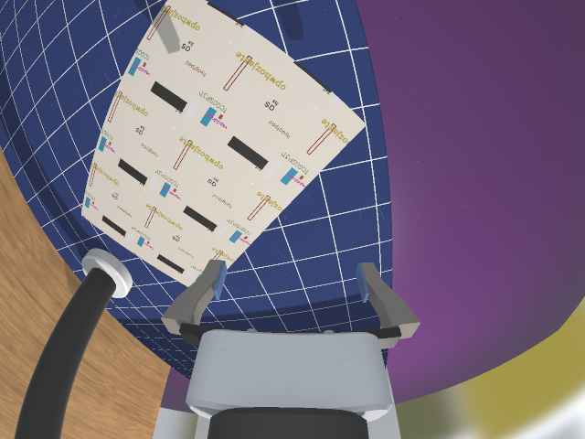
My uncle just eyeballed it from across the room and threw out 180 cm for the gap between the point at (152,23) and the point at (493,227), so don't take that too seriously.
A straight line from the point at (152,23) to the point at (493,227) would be 158.6 cm long.
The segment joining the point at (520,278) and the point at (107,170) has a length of 242 cm.
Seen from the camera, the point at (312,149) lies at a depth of 21.2 cm.
